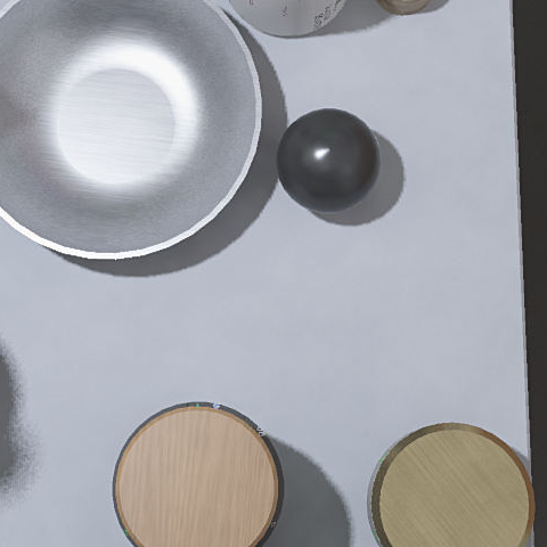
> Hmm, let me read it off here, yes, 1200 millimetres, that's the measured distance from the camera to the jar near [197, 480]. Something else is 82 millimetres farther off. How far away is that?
1282 millimetres
